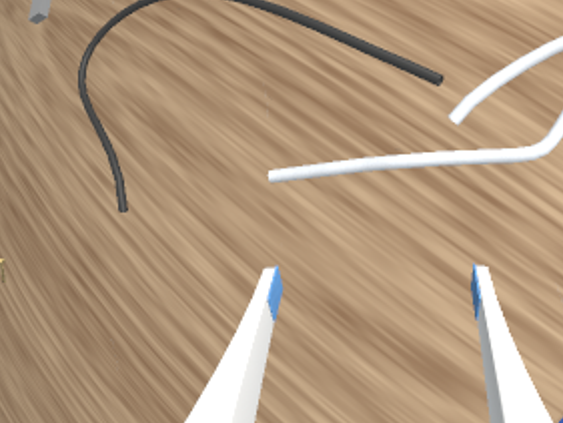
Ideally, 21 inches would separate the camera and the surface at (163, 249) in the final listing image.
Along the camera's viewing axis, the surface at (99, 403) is 12.3 inches out.
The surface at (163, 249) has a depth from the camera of 11.7 inches.
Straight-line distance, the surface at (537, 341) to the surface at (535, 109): 4.3 inches.
